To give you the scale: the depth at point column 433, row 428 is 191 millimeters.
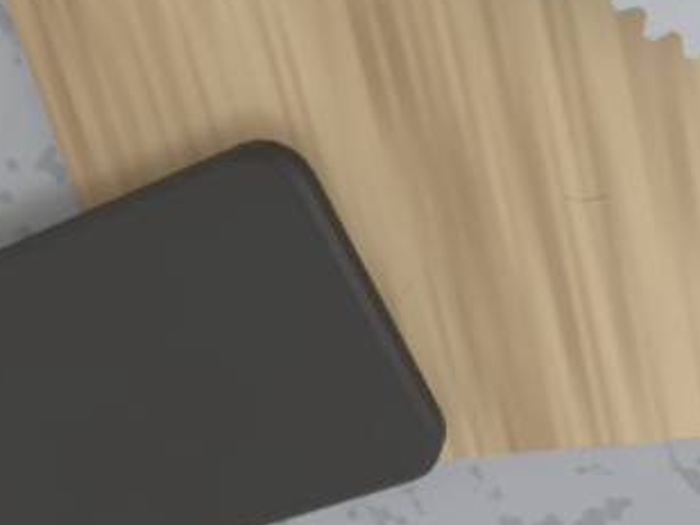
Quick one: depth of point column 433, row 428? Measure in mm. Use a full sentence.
The depth of point column 433, row 428 is 191 millimeters.
